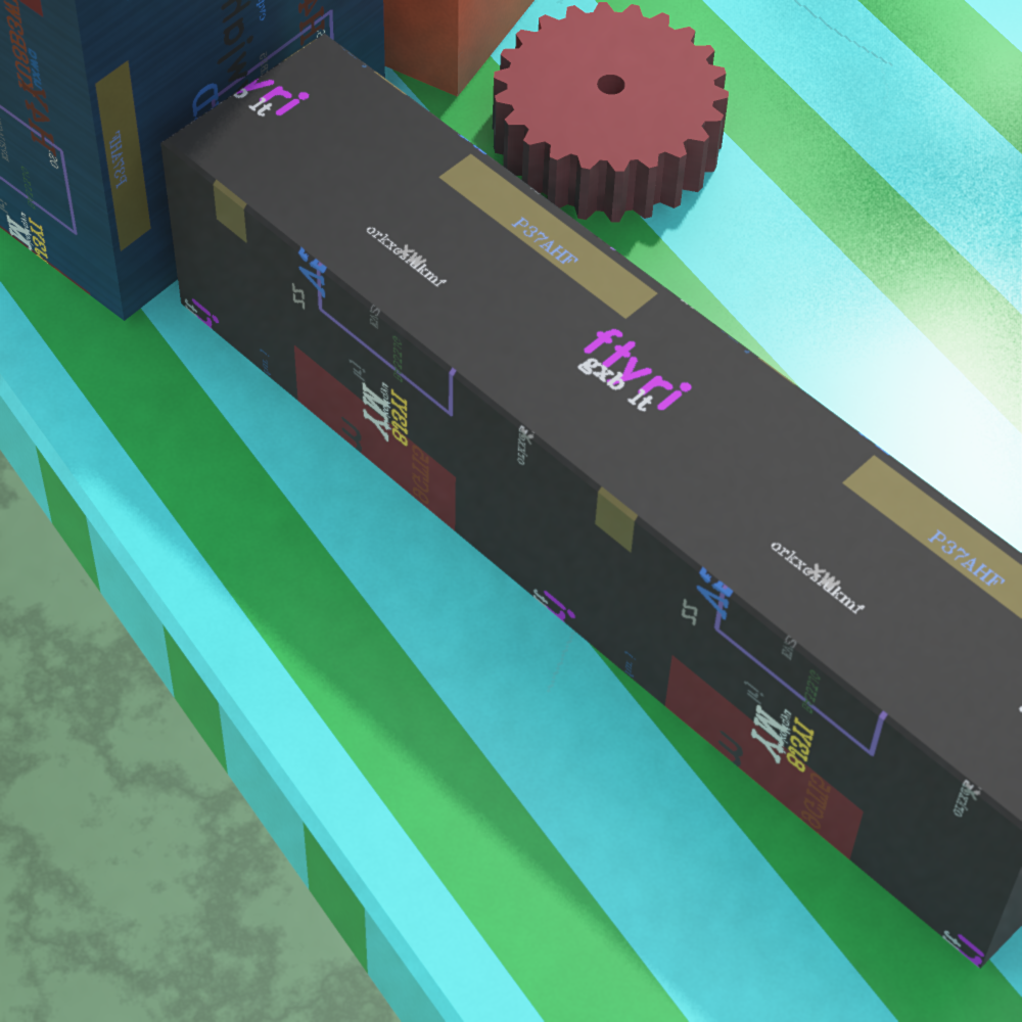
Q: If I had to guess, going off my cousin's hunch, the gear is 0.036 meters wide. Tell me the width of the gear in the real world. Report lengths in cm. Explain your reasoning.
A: Depth ≈ 51.4 cm
Edge pixels: (493, 103), (725, 120)
Span in pixels = √((725 - 493)² + (120 - 103)²) = 233 px
Focal length ≈ 2550 px
Physical span = depth × span in pixels / focal length = 51.4 × 233 / 2550 = 4.7 cm
